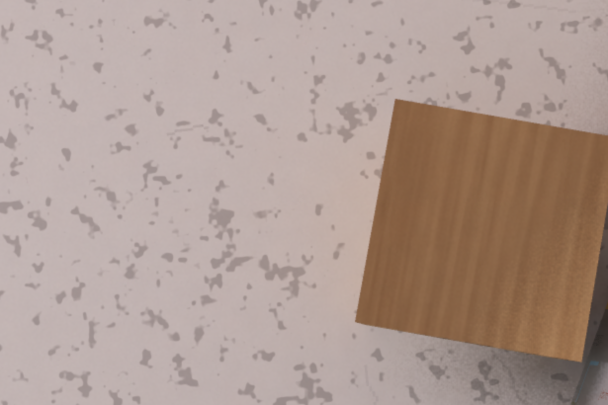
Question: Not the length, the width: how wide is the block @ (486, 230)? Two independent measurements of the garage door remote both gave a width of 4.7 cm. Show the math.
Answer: Distance from the camera: about 27.5 cm
Edge pixels: (375, 211), (599, 250)
Span in the image = sqrt((599 - 375)^2 + (250 - 211)^2) = 227 px
Focal length: about 1360 px
Real span = distance from the camera * span in the image / focal length = 27.5 * 227 / 1360 = 4.6 cm
